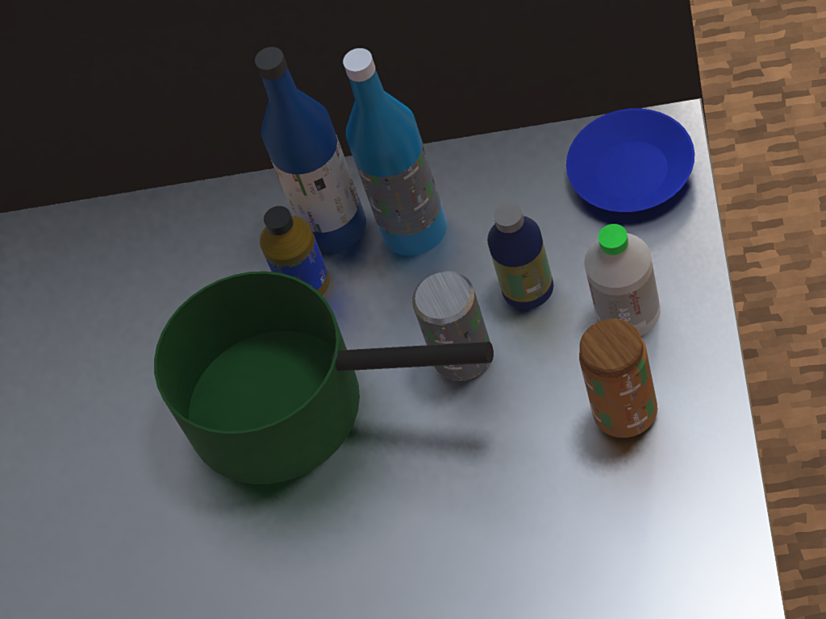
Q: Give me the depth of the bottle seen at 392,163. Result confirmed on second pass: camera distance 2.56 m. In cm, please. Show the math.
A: Distance from the camera ≈ 256.0 cm (as stated)
No estimate is needed, so the answer is 256.0 cm.
